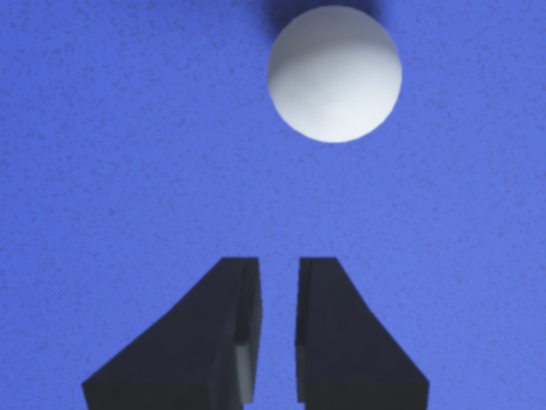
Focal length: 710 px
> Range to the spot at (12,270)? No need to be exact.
23 cm
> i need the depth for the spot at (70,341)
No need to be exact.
24 cm
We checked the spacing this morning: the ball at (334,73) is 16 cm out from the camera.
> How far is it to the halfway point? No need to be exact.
8 cm
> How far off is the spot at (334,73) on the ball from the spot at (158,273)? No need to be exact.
11 cm
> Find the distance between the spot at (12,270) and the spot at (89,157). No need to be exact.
5 cm
